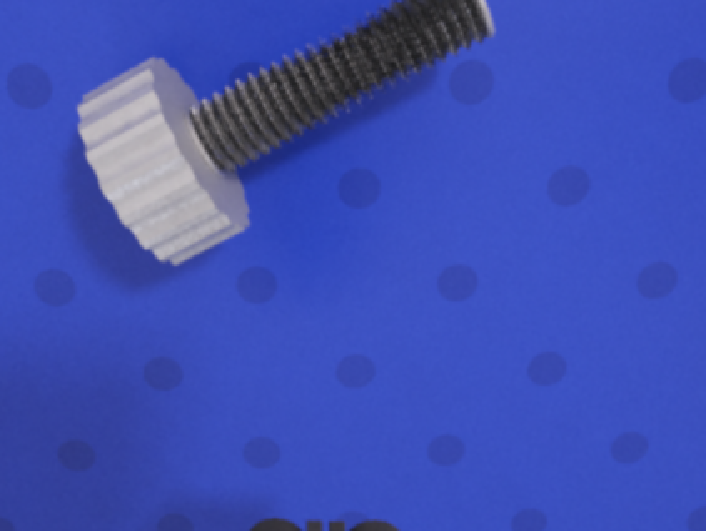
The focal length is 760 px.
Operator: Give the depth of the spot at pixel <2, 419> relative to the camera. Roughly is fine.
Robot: The depth is 14 cm.
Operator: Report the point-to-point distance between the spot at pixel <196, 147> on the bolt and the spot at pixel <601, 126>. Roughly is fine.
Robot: Roughly 7 cm.
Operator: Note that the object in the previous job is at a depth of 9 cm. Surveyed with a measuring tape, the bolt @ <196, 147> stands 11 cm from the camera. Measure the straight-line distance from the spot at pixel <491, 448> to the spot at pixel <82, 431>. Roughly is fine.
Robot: I get 8 cm.
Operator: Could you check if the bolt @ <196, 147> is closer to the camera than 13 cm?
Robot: Yes.
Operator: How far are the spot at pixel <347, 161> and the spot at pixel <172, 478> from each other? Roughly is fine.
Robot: Straight line: 8 cm.
